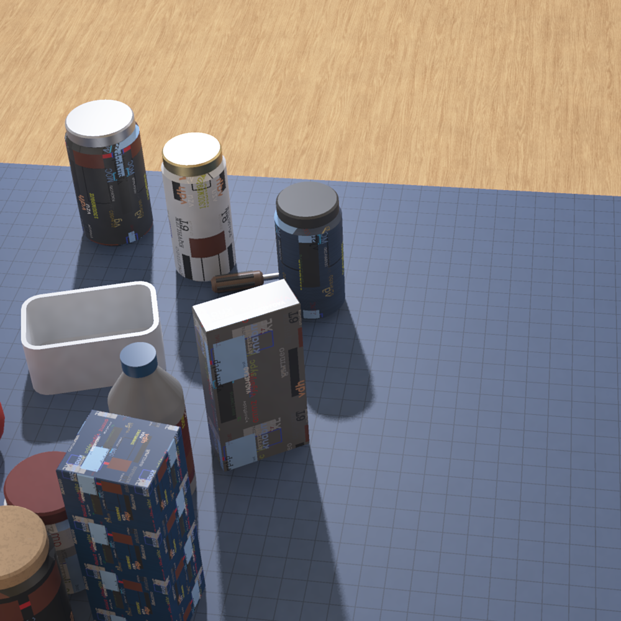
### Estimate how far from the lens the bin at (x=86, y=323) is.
I'd say 1360 mm.

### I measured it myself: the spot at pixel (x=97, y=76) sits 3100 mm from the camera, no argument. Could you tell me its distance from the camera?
According to the information above, 3100 mm.

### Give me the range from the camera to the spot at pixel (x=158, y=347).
The depth is 1296 mm.

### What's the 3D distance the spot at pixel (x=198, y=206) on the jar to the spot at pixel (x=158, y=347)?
It comes to 155 mm.

